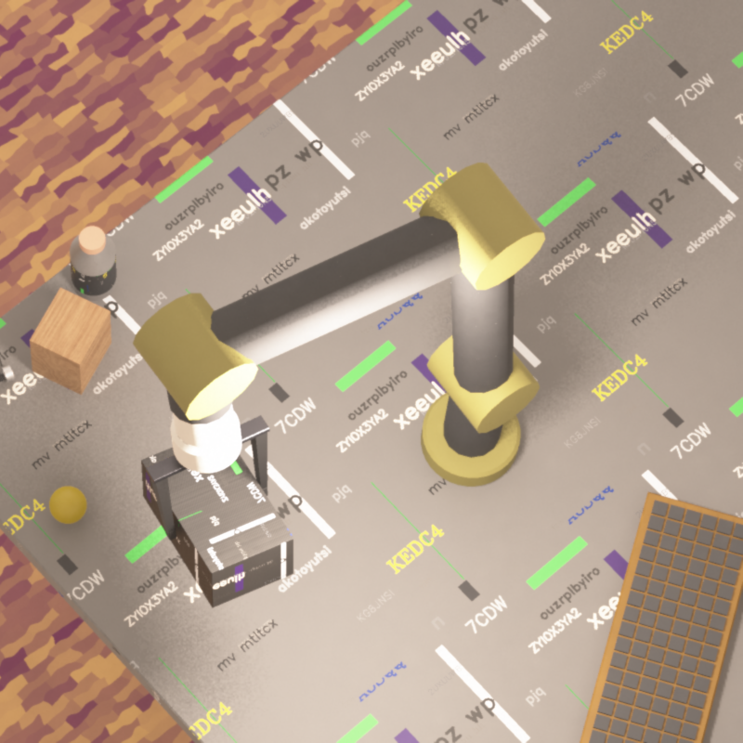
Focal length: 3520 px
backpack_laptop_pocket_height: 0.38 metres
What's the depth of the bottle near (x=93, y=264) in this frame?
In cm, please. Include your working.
Real size ≈ 5.1 cm
Edge pixels: (71, 264), (115, 262)
Size in the image = sqrt((115 - 71)^2 + (264 - 262)^2) = 44 px
Distance from the camera = focal length * real size / size in the image = 3520 * 5.1 / 44 = 408.0 cm
